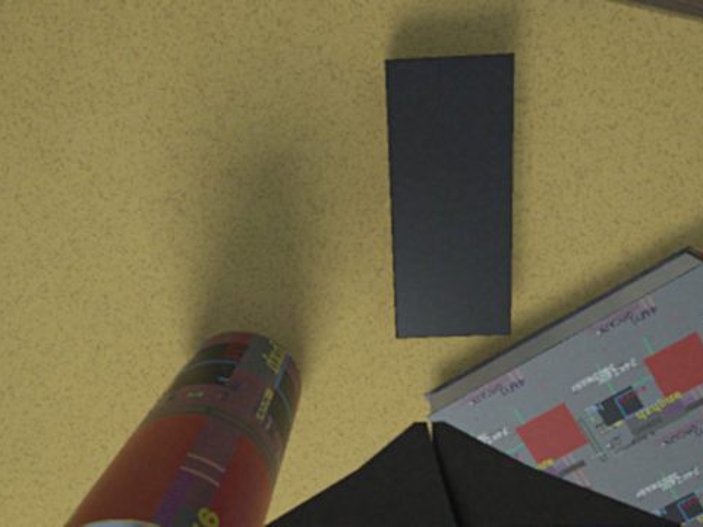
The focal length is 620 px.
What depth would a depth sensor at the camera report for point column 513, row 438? 262 mm
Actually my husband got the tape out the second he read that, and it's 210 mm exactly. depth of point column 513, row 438 210 mm
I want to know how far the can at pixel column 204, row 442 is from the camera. 152 mm
